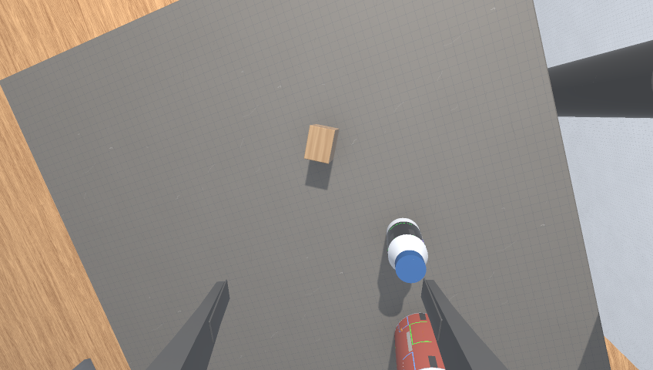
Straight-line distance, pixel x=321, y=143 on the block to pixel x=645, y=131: 717mm.
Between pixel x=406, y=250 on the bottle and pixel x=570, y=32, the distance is 828mm.
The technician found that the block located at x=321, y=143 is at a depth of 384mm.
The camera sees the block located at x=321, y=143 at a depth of 384mm.
